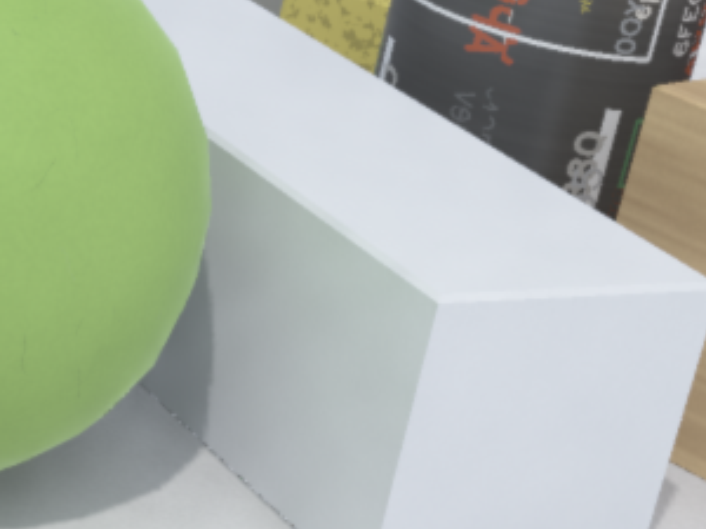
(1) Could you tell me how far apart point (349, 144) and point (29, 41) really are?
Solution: 7.8 centimetres
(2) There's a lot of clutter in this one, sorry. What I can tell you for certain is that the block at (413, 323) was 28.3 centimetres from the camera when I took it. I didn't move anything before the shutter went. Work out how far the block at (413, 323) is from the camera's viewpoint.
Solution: 28.3 centimetres
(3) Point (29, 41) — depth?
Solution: 26.2 centimetres
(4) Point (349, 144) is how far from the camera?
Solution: 32.9 centimetres
